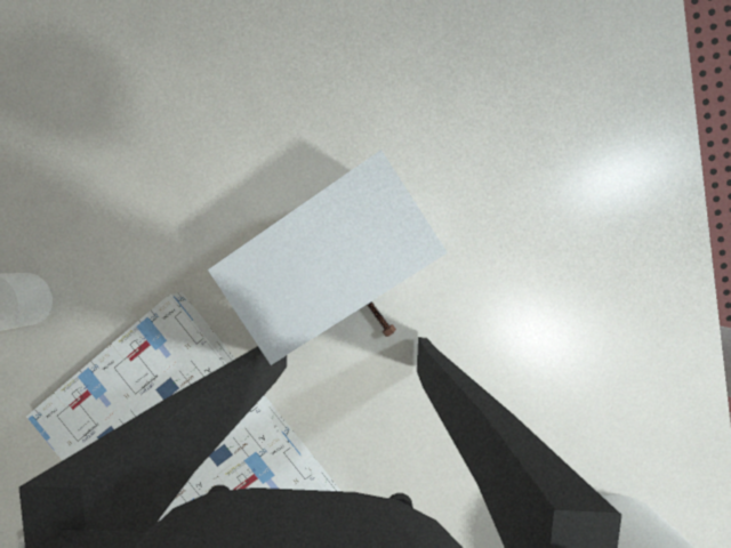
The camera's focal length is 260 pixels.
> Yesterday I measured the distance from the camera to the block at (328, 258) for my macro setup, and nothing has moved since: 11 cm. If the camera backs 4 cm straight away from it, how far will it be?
15 cm.
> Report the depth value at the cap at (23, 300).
17 cm.
